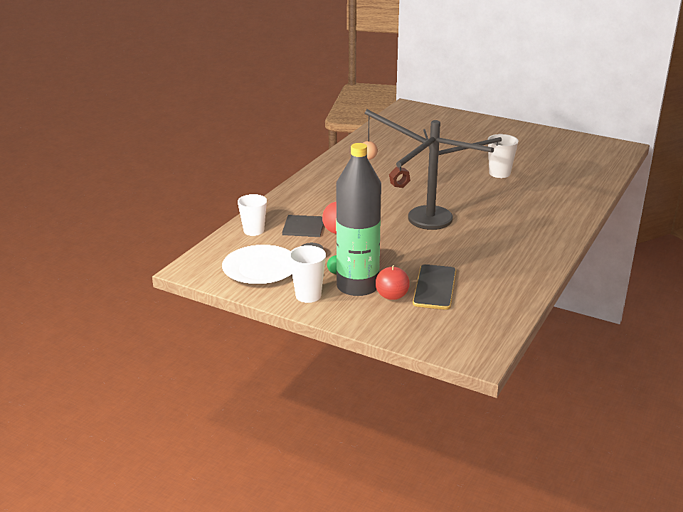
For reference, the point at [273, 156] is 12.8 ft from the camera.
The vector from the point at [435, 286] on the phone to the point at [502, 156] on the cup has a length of 1.4 ft.
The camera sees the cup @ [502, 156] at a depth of 6.9 ft.
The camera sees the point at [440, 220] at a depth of 6.8 ft.
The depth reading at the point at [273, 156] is 12.8 ft.
